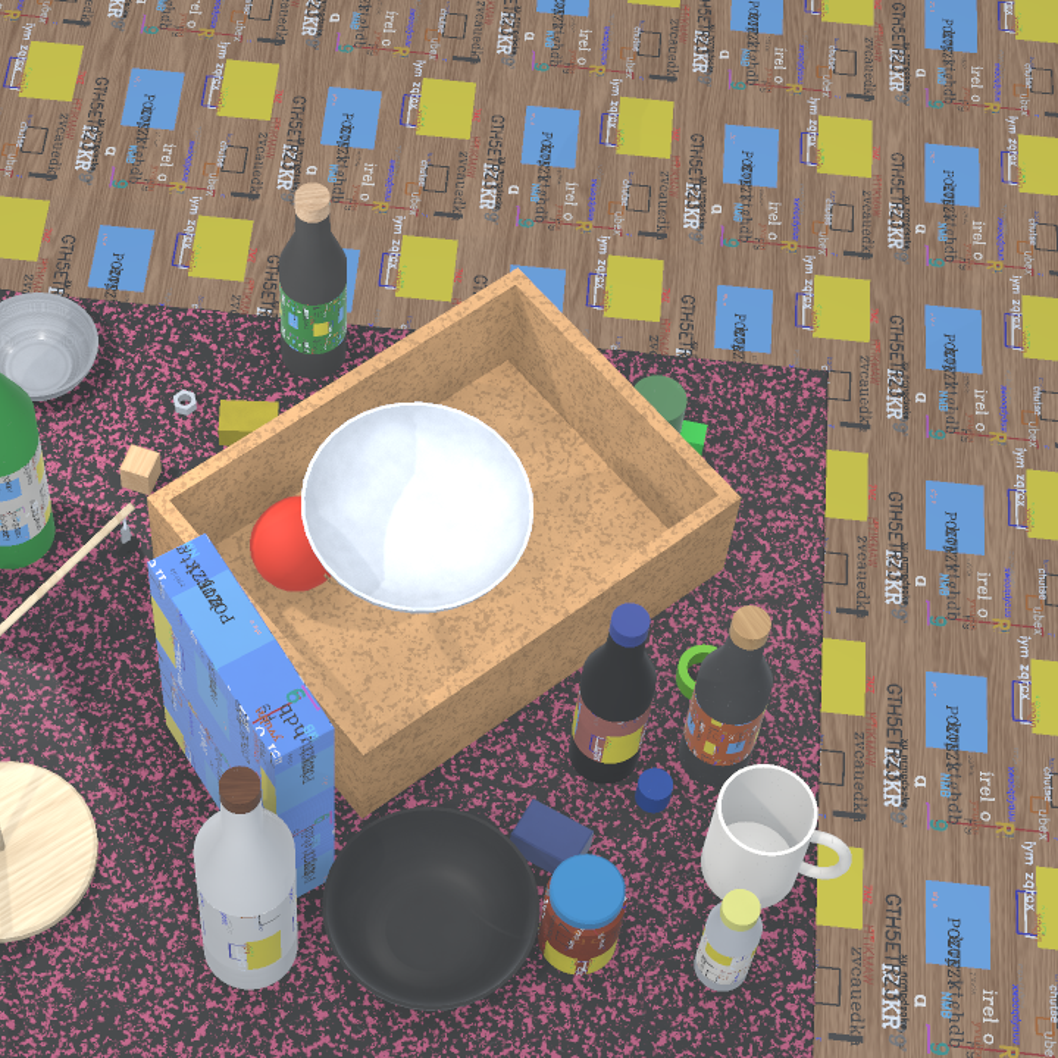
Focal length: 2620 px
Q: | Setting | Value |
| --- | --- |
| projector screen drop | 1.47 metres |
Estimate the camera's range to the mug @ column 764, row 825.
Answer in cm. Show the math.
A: Physical size ≈ 10.3 cm
Edges: (702, 860), (816, 811)
Apparent size = √((816 − 702)² + (860 − 811)²) = 124 px
Depth = focal length × physical size / apparent size = 2620 × 10.3 / 124 = 217.6 cm
